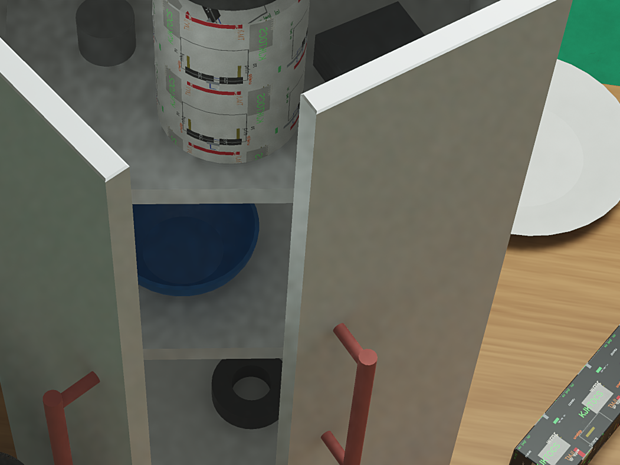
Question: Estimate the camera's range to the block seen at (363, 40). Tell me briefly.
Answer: About 40 inches from the camera.

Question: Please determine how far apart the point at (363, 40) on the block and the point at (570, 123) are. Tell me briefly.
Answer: Around 21.5 inches, point to point.

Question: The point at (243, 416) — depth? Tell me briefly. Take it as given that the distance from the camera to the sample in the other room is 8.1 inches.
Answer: Depth: 51.2 inches.

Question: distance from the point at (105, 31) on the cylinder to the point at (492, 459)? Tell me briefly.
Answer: Straight line: 20.4 inches.

